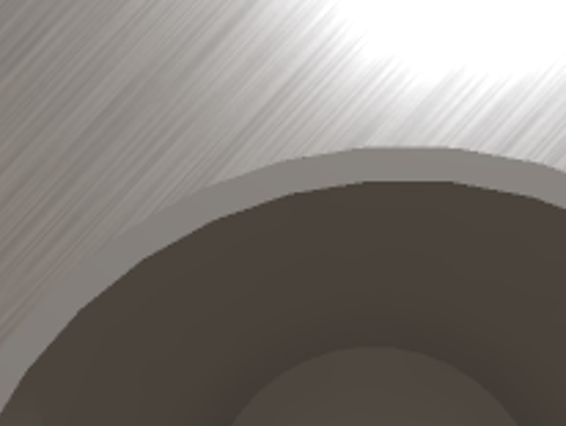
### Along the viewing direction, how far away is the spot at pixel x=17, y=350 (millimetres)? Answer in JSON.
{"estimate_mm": 99}

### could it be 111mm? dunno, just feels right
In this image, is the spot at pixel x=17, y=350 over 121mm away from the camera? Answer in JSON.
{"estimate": false}

